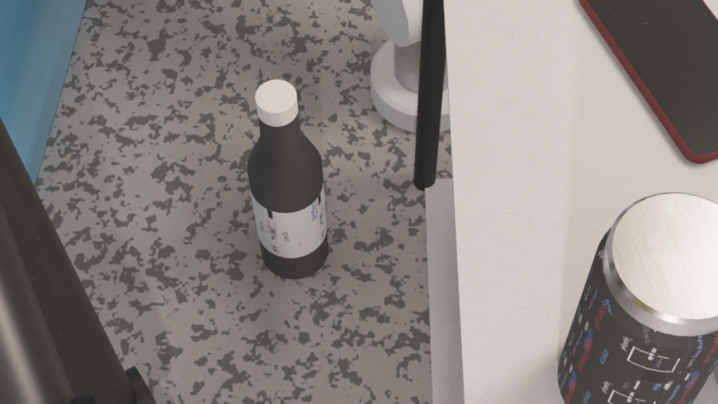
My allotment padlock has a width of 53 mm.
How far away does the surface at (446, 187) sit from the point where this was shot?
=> 1059 mm
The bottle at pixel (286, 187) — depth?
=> 893 mm
